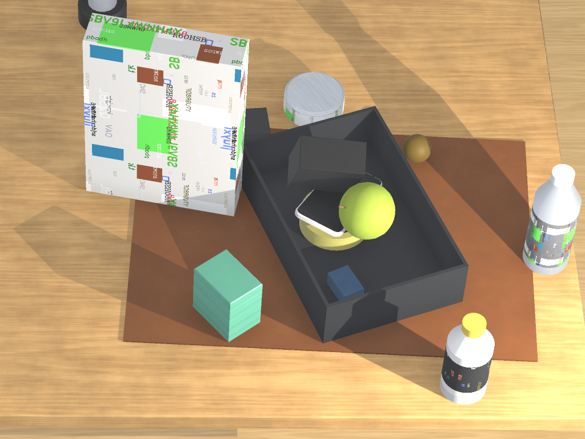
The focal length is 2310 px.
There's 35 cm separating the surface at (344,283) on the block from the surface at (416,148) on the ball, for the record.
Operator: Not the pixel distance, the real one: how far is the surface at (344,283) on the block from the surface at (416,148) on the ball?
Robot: 35 cm
